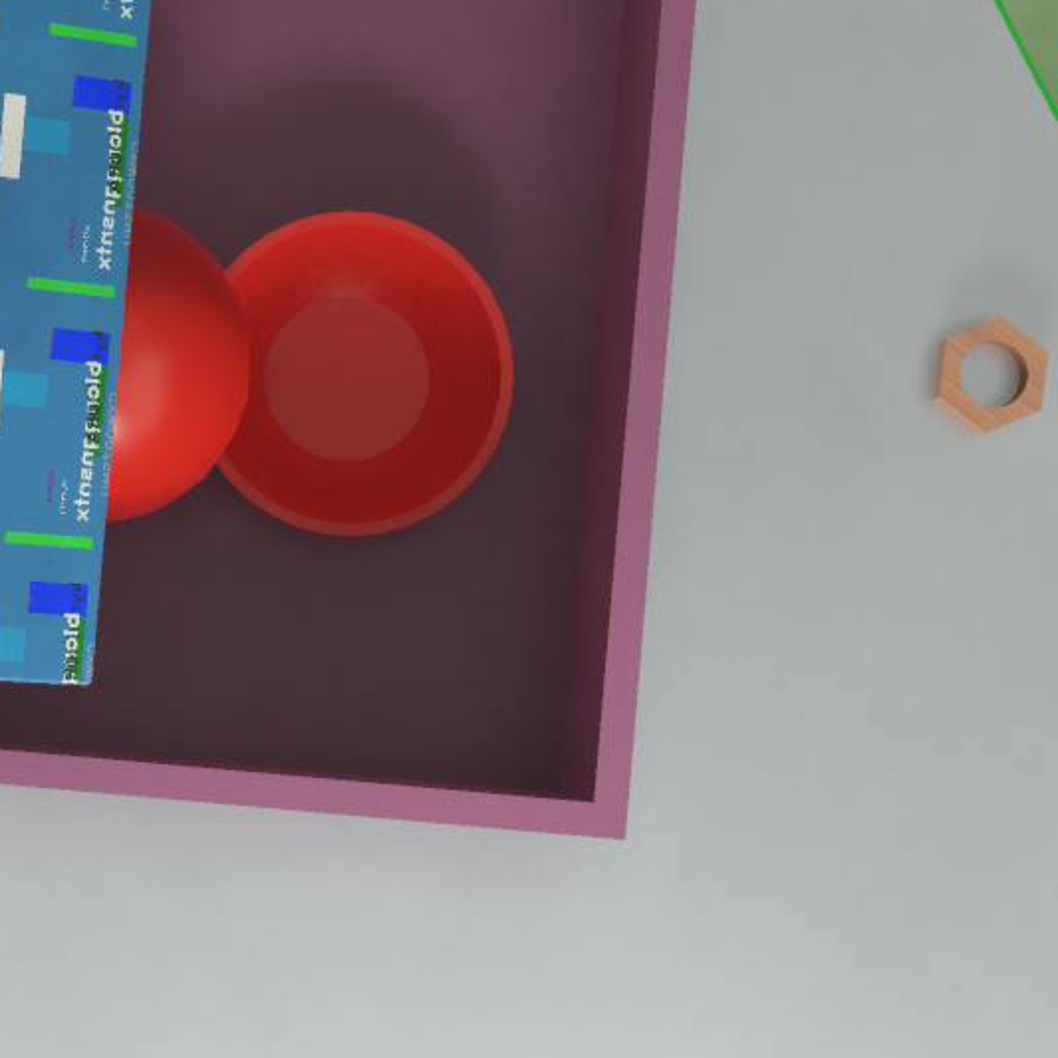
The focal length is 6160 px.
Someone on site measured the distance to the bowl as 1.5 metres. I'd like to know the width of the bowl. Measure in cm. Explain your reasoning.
Distance: about 150.0 cm (from the question)
Edges: (250, 369), (510, 380)
Span in the image = sqrt((510 - 250)^2 + (380 - 369)^2) = 260 px
Physical span = distance * span in the image / focal length = 150.0 * 260 / 6160 = 6.3 cm
